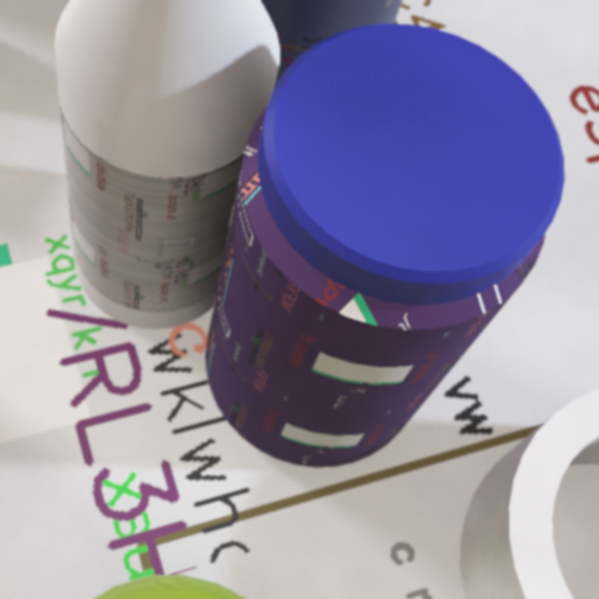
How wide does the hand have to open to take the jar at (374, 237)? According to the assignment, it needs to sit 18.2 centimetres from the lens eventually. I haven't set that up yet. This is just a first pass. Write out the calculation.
Depth ≈ 24.6 cm
Edges: (239, 182), (498, 312)
Apparent size = √((498 - 239)² + (312 - 182)²) = 290 px
Focal length ≈ 1010 px
Physical size = depth · apparent size / focal length = 24.6 · 290 / 1010 = 7.1 cm
